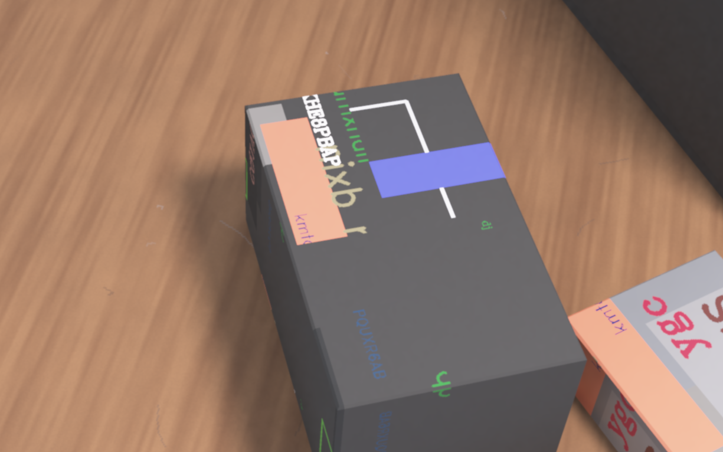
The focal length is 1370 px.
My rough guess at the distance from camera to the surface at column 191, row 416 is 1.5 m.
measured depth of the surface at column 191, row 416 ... 0.471 m
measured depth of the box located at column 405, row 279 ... 0.434 m
